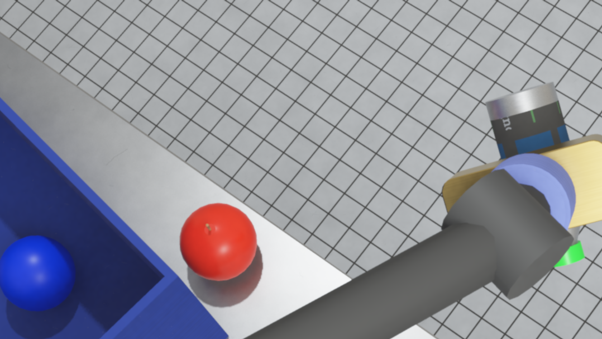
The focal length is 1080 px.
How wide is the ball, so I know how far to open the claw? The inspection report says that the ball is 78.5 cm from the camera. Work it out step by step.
Distance from the camera = 78.5 cm (your figure)
Opposite edges: (9, 300), (63, 246)
Size in the image = sqrt((63 - 9)^2 + (300 - 246)^2) = 76 px
True size = distance from the camera * size in the image / focal length = 78.5 * 76 / 1080 = 5.5 cm
